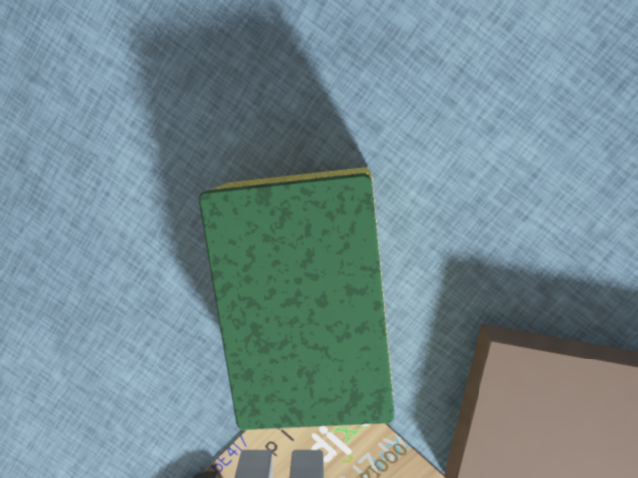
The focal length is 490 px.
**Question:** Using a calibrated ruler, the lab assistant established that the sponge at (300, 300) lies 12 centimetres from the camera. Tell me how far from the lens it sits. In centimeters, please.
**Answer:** 12 cm

